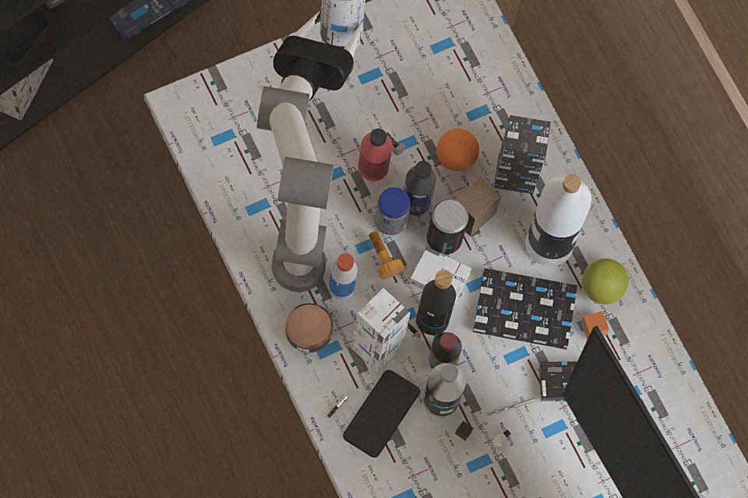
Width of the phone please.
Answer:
That'd be about 7 cm.
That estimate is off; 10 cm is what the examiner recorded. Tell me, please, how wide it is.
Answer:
It's 10 cm.
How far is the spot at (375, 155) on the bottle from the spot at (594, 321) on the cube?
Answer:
It comes to 67 cm.
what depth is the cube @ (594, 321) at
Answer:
It's 608 cm away.
